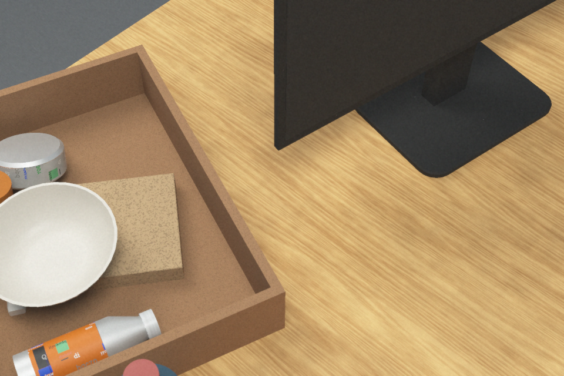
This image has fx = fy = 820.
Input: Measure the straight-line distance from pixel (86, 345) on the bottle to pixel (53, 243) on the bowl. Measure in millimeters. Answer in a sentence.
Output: They're about 143 mm apart.
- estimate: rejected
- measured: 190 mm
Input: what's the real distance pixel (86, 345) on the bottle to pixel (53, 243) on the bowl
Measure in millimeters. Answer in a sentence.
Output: I get 190 mm.
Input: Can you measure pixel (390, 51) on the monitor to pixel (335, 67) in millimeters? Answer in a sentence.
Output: It comes to 105 mm.
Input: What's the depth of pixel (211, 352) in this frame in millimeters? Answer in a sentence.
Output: That's 1108 mm.
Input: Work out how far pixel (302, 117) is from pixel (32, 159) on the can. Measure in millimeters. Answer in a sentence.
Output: I get 418 mm.
